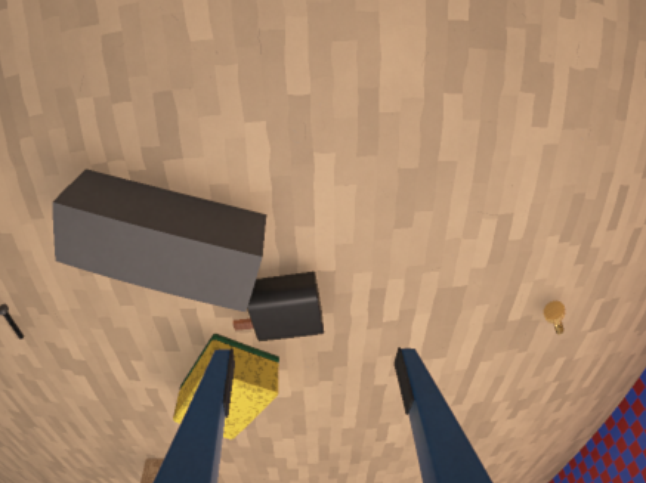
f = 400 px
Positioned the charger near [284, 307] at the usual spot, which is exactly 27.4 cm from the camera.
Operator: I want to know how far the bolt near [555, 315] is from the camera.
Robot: About 32.7 cm
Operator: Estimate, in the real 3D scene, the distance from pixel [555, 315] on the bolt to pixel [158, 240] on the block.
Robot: About 33.6 cm
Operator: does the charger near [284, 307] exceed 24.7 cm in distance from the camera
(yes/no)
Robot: Yes
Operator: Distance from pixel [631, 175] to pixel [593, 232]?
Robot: About 6.1 cm
